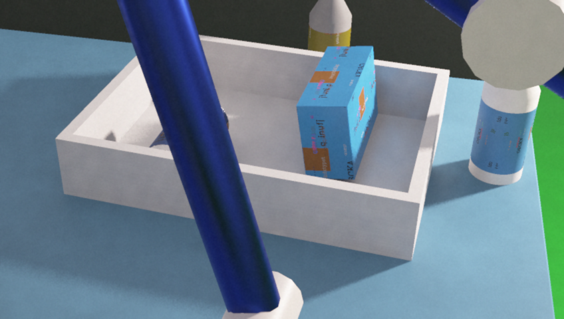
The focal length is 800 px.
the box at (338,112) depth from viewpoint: 888 millimetres
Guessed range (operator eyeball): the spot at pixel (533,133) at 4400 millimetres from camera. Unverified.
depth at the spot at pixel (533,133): 2412 millimetres
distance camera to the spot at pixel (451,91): 1142 millimetres
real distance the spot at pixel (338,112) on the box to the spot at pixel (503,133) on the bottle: 193 millimetres
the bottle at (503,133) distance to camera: 912 millimetres
